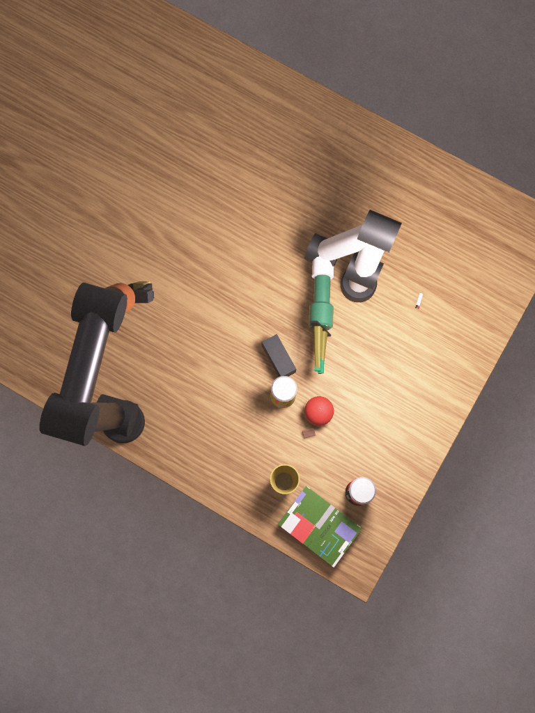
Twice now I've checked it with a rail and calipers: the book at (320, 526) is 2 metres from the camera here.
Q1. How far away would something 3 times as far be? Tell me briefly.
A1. Going by the figure you gave, it's 6 metres.

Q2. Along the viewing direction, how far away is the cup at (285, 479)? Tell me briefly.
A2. The cup at (285, 479) sits 2.05 metres from the camera.

